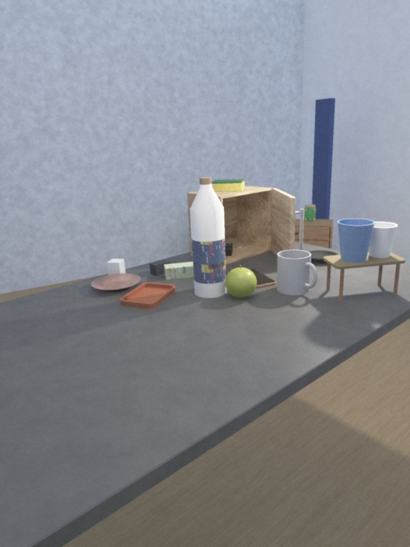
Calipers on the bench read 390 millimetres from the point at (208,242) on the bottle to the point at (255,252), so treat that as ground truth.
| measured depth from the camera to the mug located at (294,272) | 928 millimetres. |
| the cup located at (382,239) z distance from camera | 892 millimetres. |
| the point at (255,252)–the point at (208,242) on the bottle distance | 390 millimetres. |
